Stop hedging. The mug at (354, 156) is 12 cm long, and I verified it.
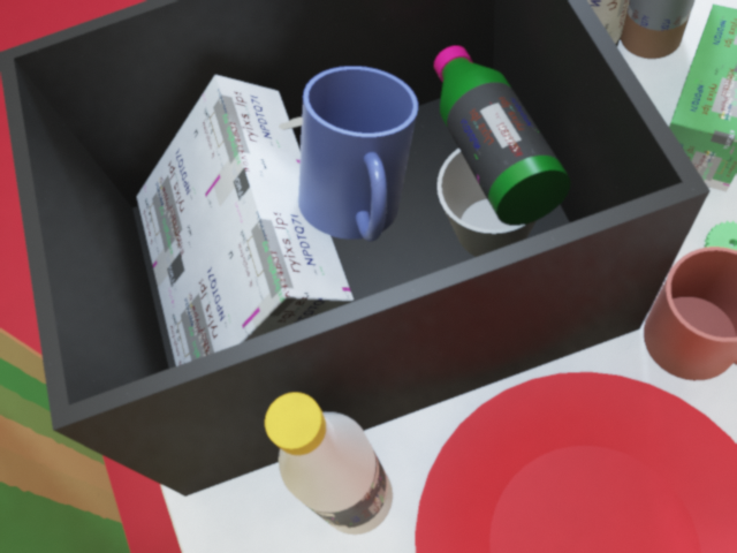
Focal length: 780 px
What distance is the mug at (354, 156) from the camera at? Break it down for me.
True size ≈ 12.0 cm (given)
Edge pixels: (343, 237), (365, 68)
Apparent size = √((365 − 343)² + (237 − 68)²) = 170 px
Depth = focal length × true size / apparent size = 780 × 12.0 / 170 = 55.1 cm
